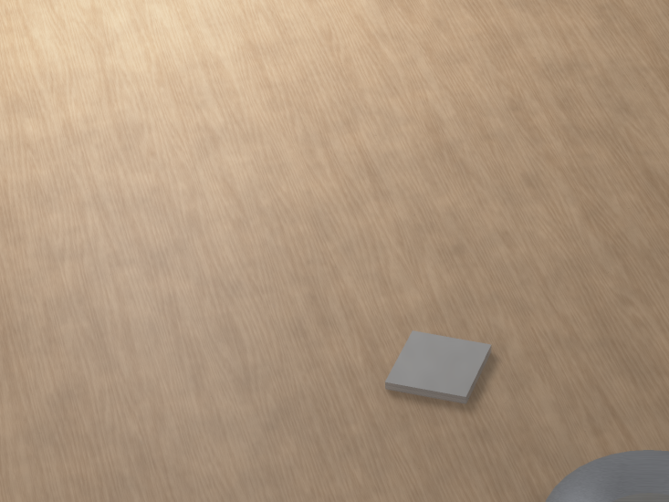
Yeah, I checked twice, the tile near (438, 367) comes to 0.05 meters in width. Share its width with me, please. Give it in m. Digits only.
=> 0.05
